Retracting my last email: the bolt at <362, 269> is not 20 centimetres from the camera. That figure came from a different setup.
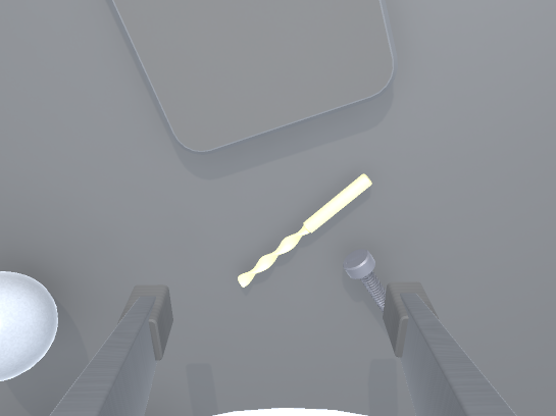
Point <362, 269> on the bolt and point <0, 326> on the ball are 13 centimetres apart.
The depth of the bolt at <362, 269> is 16 centimetres.
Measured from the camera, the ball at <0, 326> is 15 centimetres away.
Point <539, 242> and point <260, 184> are 11 centimetres apart.
